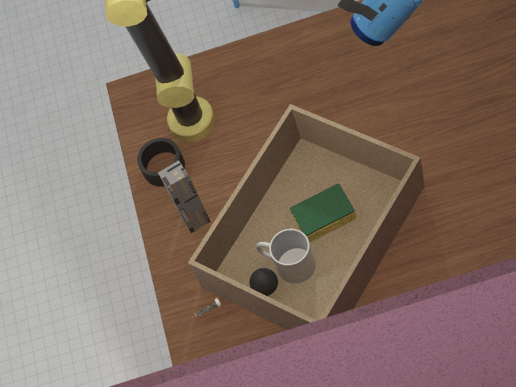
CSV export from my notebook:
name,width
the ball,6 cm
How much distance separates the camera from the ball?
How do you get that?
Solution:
Actual size = 6.0 cm (as stated)
Edge pixels: (251, 274), (277, 287)
Apparent size = √((277 - 251)² + (287 - 274)²) = 29 px
Focal length ≈ 1230 px
Distance from the camera = focal length · actual size / apparent size = 1230 · 6.0 / 29 = 254.5 cm
